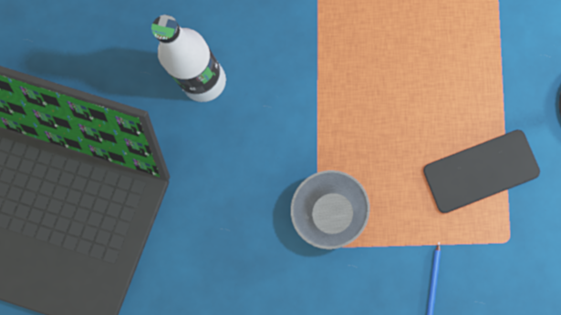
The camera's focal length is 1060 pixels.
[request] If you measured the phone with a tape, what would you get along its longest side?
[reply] It comes to about 15 cm.
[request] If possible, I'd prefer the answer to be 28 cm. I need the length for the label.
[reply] I'd put the phone at 15 cm.
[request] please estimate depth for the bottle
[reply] The camera is 130 cm from the bottle.
